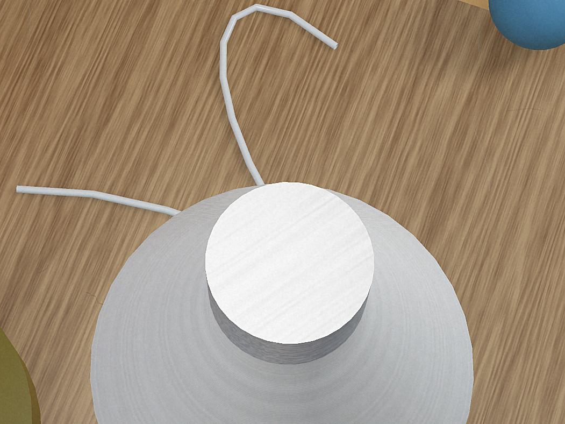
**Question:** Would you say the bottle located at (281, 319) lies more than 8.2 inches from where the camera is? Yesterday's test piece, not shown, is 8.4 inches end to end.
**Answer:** Yes

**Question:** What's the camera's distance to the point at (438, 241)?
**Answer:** 22.9 inches

